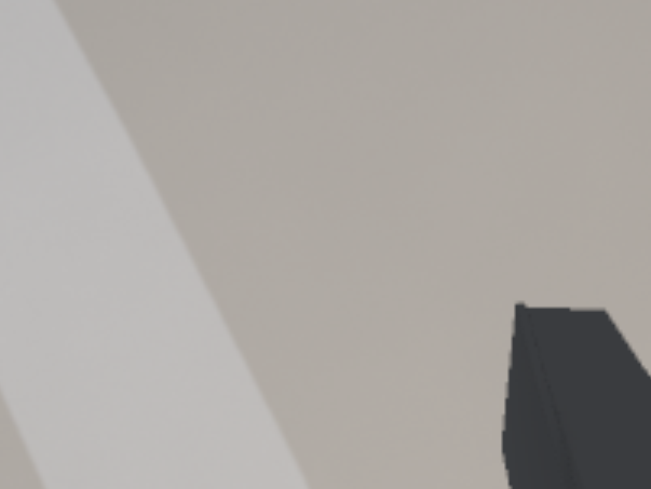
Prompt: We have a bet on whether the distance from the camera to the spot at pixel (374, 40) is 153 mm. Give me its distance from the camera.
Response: 179 mm, roughly.

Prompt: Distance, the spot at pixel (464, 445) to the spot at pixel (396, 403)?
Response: They're about 13 mm apart.

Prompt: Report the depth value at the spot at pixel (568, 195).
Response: Roughly 197 mm.

